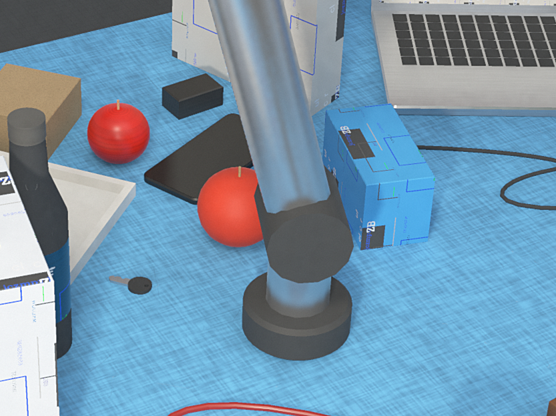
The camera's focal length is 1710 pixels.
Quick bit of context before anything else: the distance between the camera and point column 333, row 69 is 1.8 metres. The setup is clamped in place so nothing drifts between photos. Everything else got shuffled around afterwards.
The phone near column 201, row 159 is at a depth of 1.7 metres.
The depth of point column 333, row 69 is 1.8 metres.
